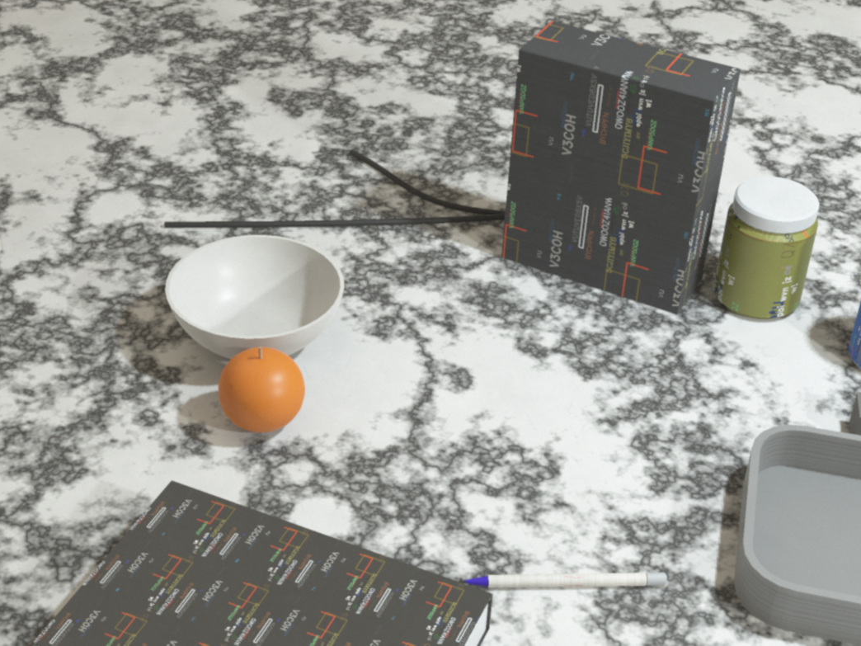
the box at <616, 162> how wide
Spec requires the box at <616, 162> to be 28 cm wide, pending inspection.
17.3 cm
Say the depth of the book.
96.5 cm
